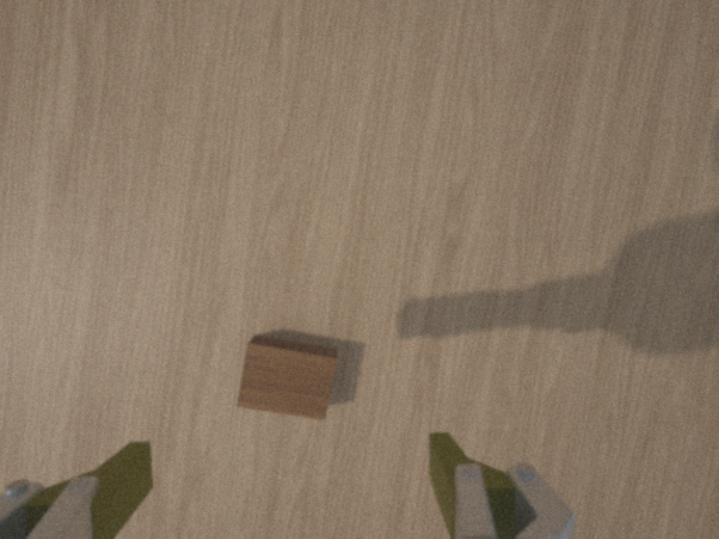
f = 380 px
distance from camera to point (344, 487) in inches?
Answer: around 9.4 inches
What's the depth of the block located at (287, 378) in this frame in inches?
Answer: around 8.3 inches
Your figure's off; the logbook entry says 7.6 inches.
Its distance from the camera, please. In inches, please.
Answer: 7.6 inches
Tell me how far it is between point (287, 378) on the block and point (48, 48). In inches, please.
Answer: around 8 inches
